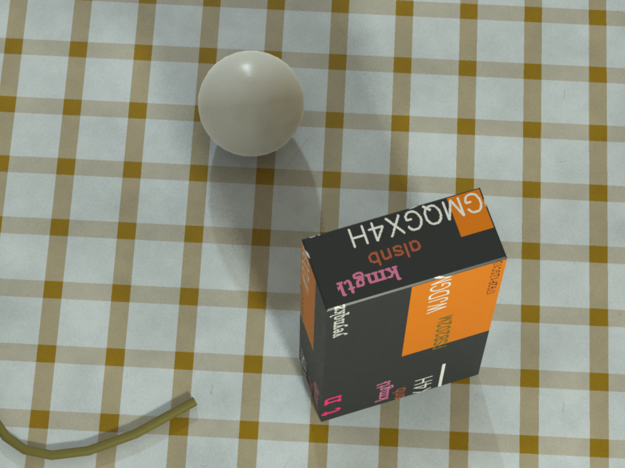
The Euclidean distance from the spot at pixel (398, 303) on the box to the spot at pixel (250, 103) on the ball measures 18.4cm.
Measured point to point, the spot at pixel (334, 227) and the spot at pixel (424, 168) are 6.1cm apart.
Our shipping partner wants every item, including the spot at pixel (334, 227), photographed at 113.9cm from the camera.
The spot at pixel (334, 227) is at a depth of 114.3cm.
